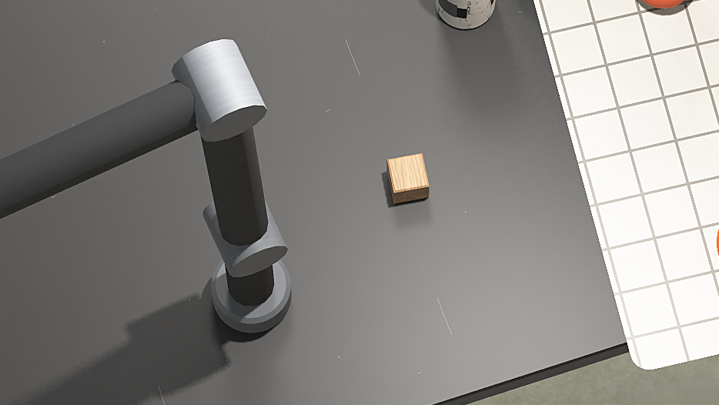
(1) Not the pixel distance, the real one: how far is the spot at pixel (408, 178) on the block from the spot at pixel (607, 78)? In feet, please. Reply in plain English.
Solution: Just about 0.7 ft.
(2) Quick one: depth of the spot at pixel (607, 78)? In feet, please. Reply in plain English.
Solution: I'd estimate 10.7 ft.
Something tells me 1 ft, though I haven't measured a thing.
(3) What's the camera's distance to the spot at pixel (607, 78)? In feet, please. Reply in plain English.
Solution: Approximately 10.7 ft.
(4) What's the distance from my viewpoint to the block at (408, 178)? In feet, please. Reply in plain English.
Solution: About 10.5 ft from the camera.
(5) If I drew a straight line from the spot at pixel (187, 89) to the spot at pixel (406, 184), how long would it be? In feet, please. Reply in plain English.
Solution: Estimated: 1.8 ft.
